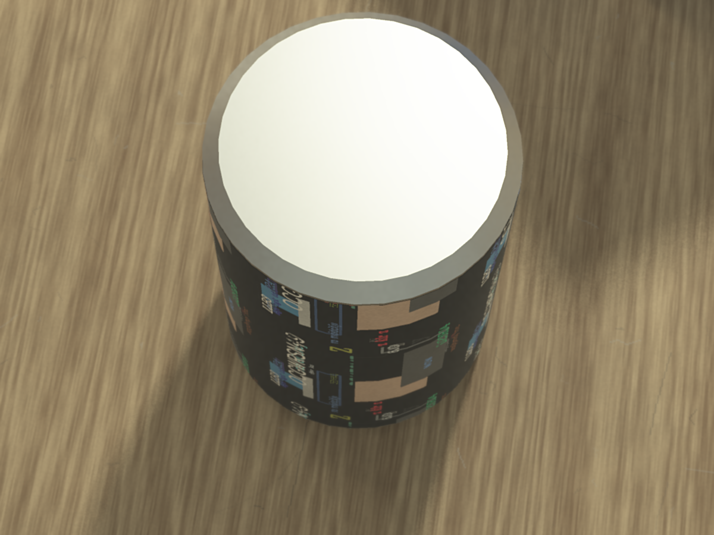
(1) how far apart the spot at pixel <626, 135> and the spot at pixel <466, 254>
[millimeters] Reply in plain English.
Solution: 146mm
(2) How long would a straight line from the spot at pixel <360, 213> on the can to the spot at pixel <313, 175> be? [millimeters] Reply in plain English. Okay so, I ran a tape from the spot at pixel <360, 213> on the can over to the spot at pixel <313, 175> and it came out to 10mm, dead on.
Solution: That's given as 10mm.
